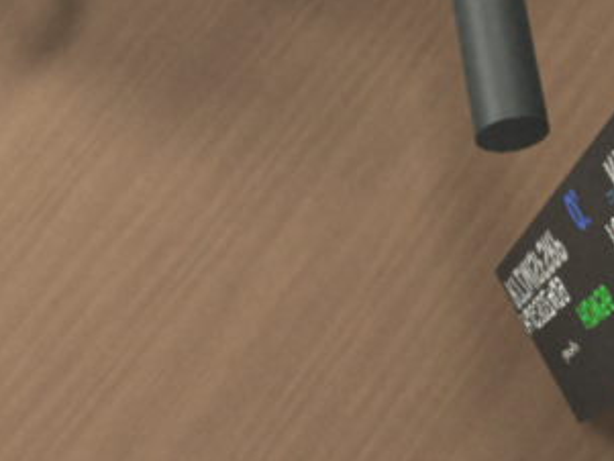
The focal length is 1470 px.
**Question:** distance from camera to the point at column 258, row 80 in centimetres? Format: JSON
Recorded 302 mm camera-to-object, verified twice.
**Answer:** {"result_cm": 30.2}

